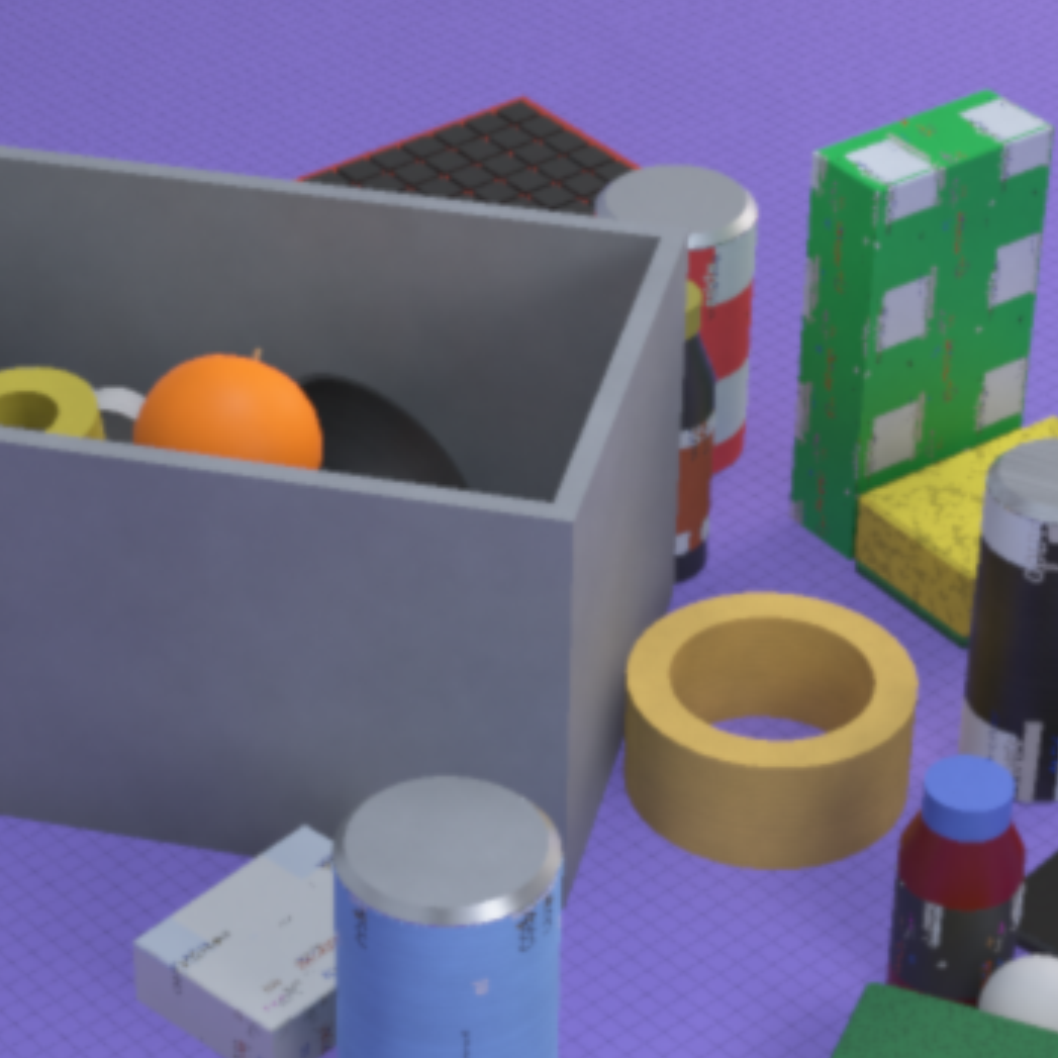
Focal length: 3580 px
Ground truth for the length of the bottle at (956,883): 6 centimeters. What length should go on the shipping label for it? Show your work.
Real span ≈ 6.0 cm (your figure)
Answer: 6.0 cm
